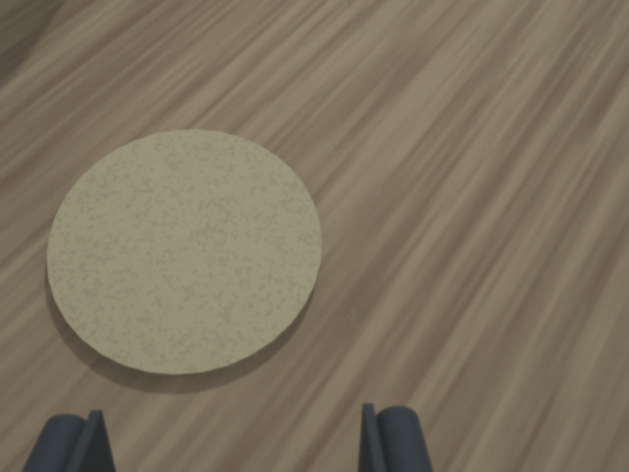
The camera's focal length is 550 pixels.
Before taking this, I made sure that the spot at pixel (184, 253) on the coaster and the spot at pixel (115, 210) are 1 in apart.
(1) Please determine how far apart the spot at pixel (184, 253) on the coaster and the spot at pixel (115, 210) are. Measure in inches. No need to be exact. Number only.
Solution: 1
